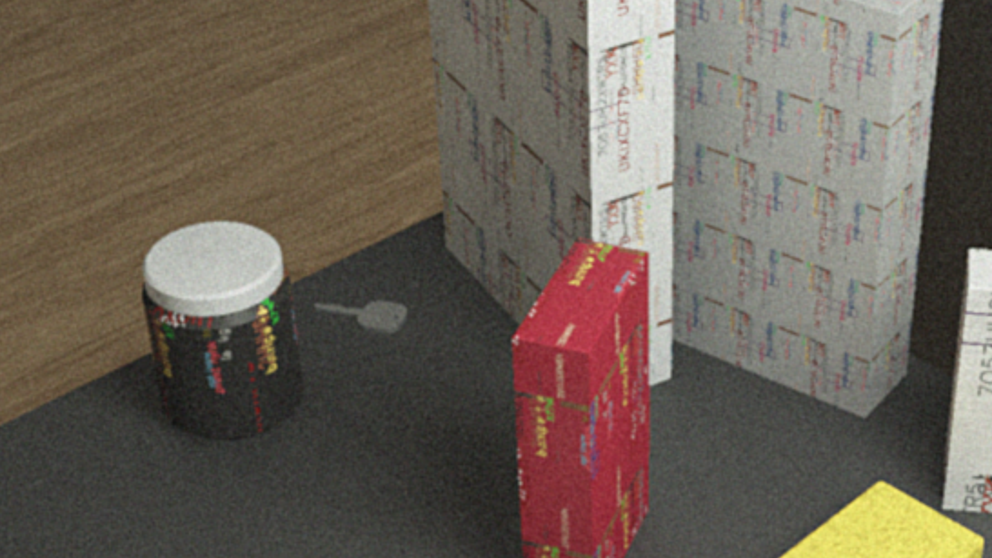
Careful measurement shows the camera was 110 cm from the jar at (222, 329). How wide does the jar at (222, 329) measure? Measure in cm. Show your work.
Depth ≈ 110.0 cm, as given
Edges: (151, 343), (293, 318)
Apparent size = √((293 - 151)² + (343 - 318)²) = 144 px
Focal length ≈ 2060 px
Actual size = depth · apparent size / focal length = 110.0 · 144 / 2060 = 7.7 cm
